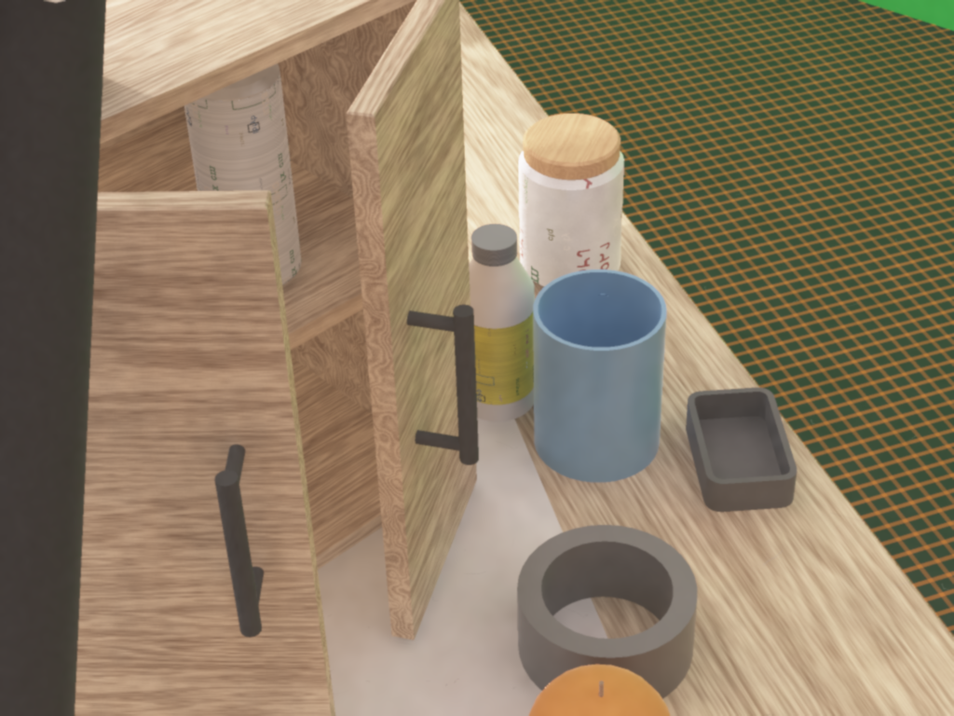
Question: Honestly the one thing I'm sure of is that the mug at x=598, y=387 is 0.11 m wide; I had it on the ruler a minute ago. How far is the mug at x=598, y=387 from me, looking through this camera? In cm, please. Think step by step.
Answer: Physical size = 11.0 cm (from the question)
Edges: (534, 376), (662, 376)
Size in the image = 662 − 534 = 128 px
Focal length ≈ 1700 px
Distance from the camera = focal length × physical size / size in the image = 1700 × 11.0 / 128 = 146.1 cm
